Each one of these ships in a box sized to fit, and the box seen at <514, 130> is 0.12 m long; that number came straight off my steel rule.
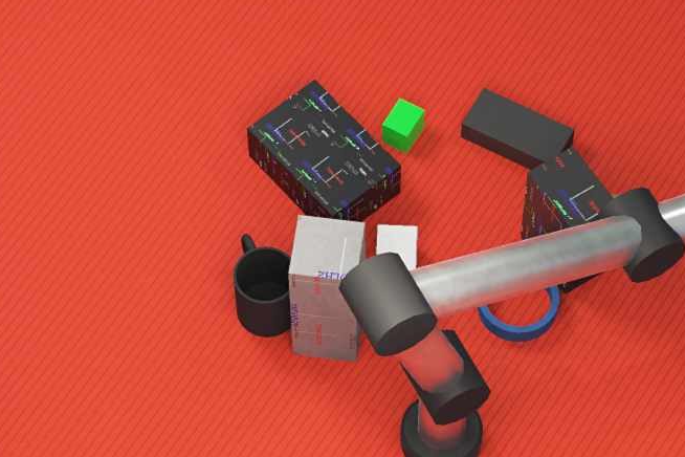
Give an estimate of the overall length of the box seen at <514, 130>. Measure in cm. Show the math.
Physical size ≈ 12.0 cm (given)
There's nothing to calculate: the length is 12.0 cm.
